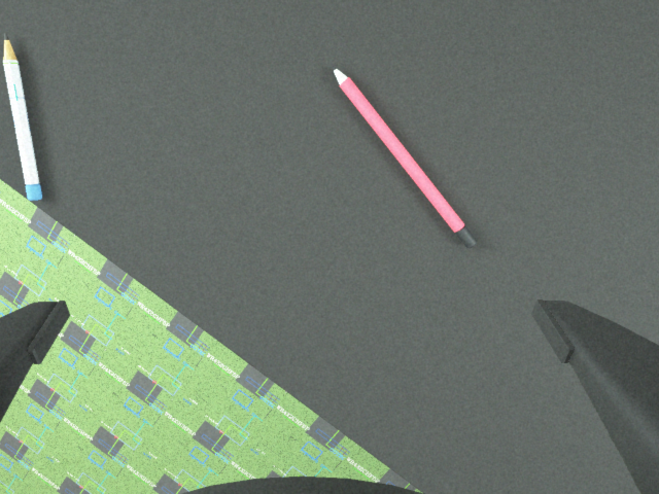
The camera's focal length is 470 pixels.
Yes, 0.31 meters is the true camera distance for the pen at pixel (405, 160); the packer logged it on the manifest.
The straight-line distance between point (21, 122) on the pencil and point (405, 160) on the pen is 0.278 meters.
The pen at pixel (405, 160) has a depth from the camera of 0.31 meters.
